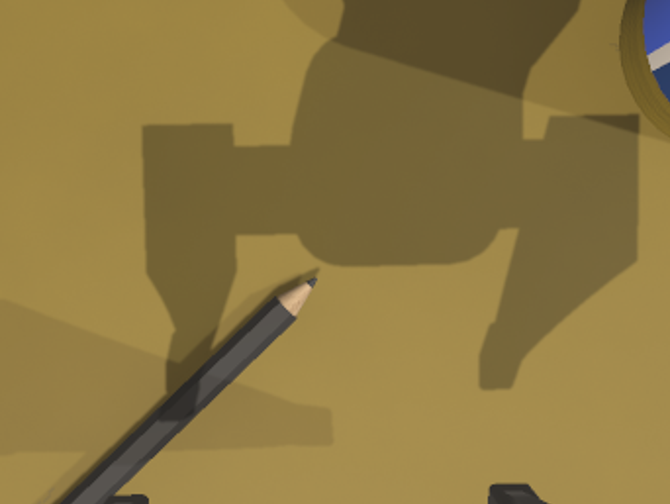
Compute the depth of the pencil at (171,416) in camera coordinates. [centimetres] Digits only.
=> 19.3
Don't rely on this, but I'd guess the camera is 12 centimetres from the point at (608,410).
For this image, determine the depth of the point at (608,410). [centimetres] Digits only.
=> 20.5
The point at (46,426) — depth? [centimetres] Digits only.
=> 20
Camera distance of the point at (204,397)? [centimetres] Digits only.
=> 19.3
